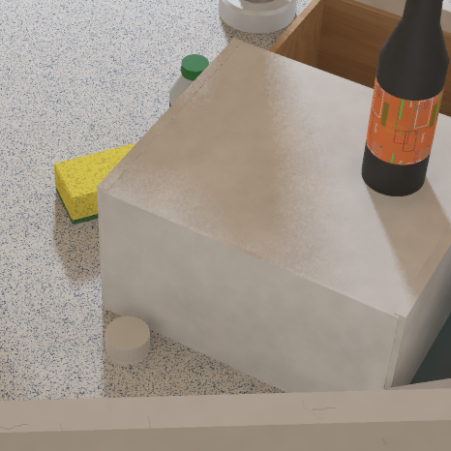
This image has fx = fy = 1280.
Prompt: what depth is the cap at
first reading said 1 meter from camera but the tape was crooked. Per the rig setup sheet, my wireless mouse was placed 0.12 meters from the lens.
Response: Estimated at 1.25 meters.

